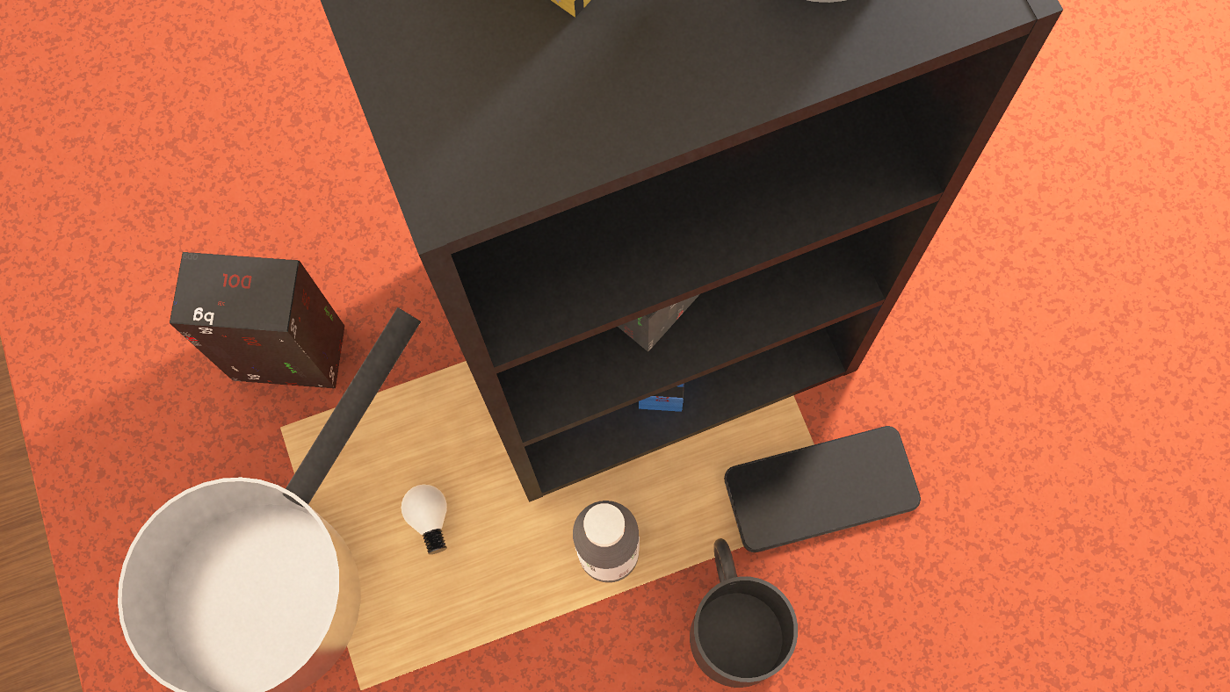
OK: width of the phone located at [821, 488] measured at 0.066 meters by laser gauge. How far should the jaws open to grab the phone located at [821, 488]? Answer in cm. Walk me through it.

Physical size ≈ 6.6 cm (given)
There's nothing to calculate: the width is 6.6 cm.
